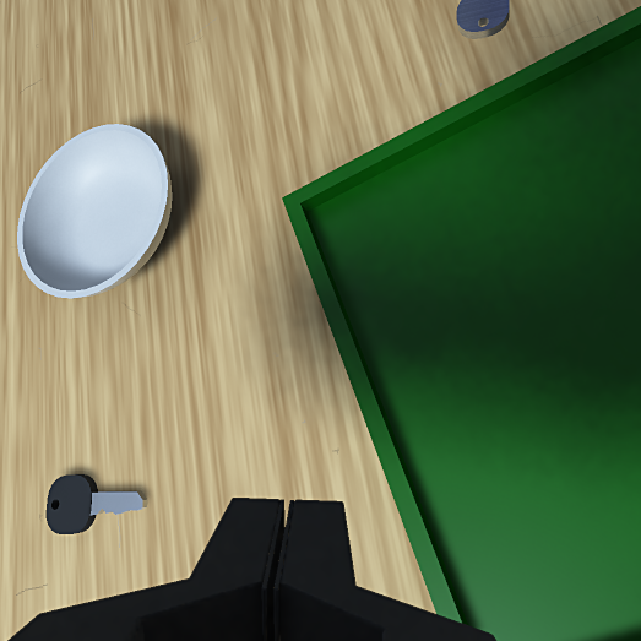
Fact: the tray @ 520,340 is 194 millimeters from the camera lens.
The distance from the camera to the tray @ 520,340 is 194 millimeters.
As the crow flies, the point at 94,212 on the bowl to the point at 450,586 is 255 millimeters.
